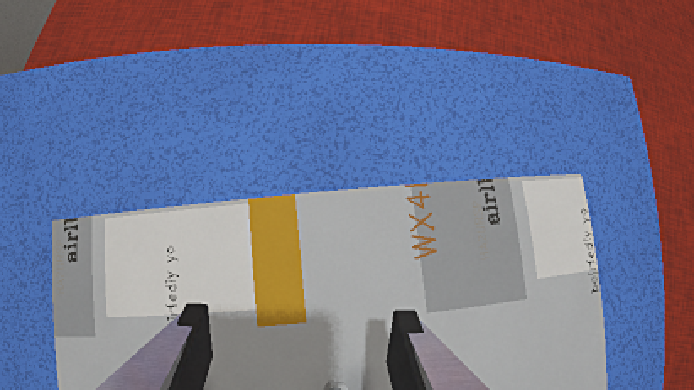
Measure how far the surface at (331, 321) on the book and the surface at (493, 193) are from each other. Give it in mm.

~81 millimeters

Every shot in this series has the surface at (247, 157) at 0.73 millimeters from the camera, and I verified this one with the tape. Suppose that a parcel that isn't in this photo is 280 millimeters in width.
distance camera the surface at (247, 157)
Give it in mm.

About 195 millimeters, going by the photo. Is 0.73 millimeters a typo?

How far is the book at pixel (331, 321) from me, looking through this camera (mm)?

~152 millimeters

